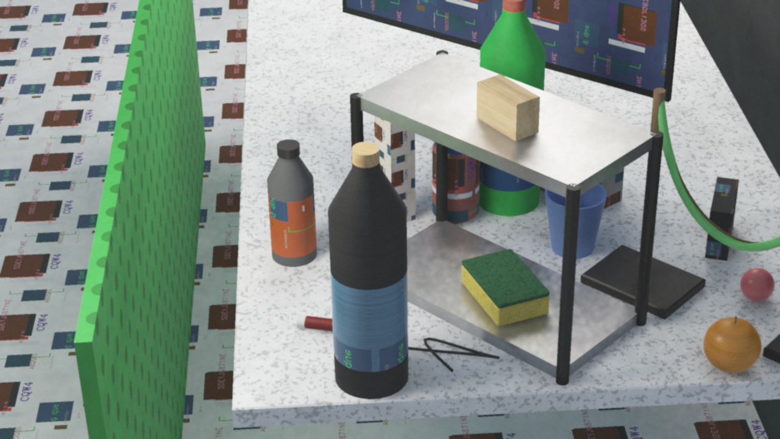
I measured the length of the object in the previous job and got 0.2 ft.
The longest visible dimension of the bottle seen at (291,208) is 0.6 ft.
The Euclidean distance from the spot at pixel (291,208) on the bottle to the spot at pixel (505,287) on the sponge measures 1 ft.
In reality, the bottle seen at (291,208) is 0.2 ft wide.
